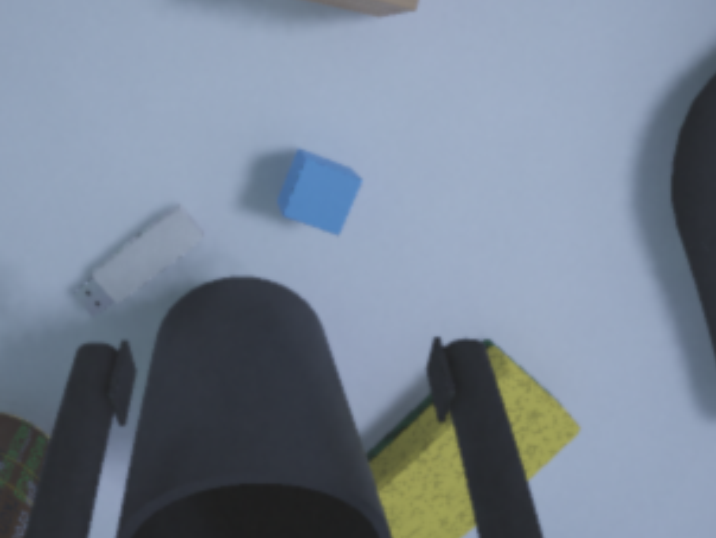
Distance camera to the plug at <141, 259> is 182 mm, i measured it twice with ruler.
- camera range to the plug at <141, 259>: 182 mm.
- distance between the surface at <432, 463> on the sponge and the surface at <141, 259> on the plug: 136 mm.
